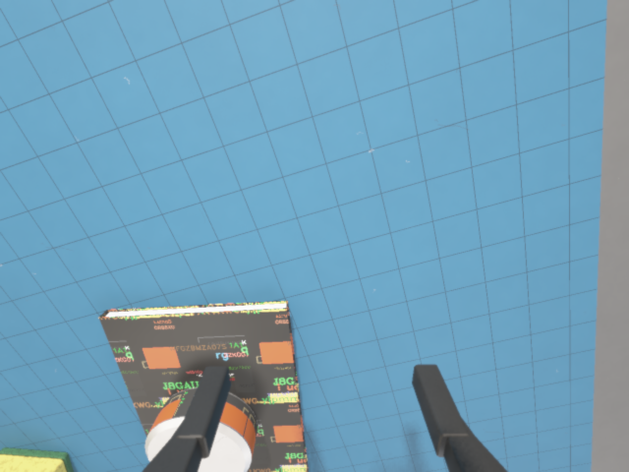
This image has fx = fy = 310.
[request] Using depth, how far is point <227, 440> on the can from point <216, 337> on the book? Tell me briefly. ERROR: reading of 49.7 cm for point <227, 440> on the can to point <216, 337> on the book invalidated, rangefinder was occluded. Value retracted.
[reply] Point <227, 440> on the can and point <216, 337> on the book are 7.7 cm apart.
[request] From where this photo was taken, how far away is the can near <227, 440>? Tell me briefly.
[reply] The can near <227, 440> sits 23.8 cm from the camera.
